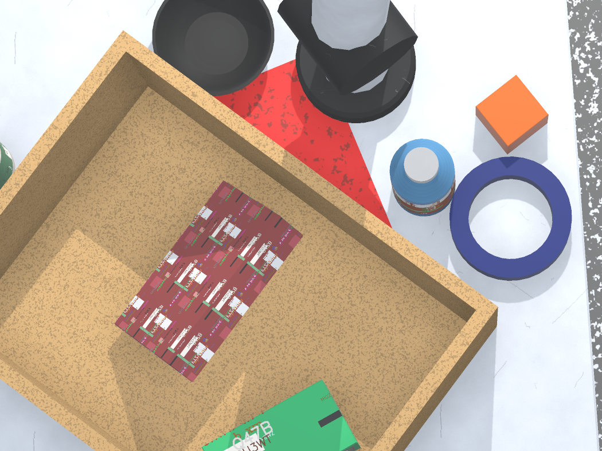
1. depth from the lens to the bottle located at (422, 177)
8 ft
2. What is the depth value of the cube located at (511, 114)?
8 ft
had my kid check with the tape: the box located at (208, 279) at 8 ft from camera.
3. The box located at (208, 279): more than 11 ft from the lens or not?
no
